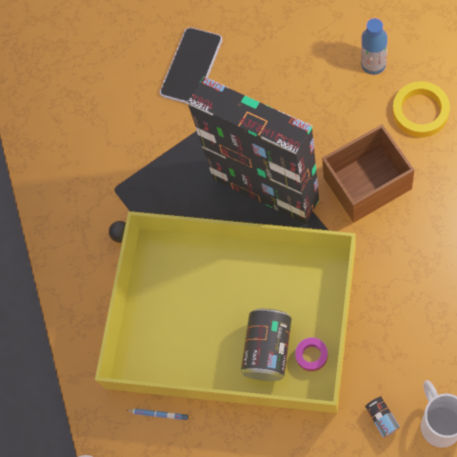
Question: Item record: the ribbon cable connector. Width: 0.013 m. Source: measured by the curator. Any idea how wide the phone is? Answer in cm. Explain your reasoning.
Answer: Depth ~ 190.4 cm
Endpoints: (174, 59), (209, 73)
Apparent span = sqrt((209 - 174)**2 + (73 - 59)**2) = 38 px
Focal length ~ 980 px
Physical span = depth * apparent span / focal length = 190.4 * 38 / 980 = 7.4 cm
